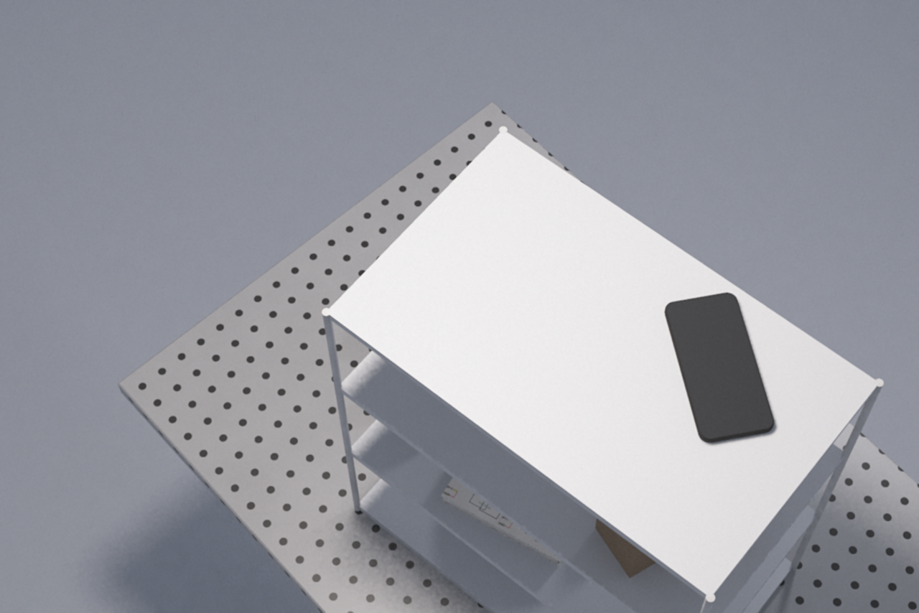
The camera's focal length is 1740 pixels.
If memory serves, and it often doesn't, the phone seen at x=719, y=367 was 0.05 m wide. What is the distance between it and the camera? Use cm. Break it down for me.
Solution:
Physical span ~ 7.3 cm
Edge pixels: (682, 377), (754, 357)
Span in pixels = sqrt((754 - 682)**2 + (377 - 357)**2) = 75 px
Depth = focal length * physical span / span in pixels = 1740 * 7.3 / 75 = 169.4 cm
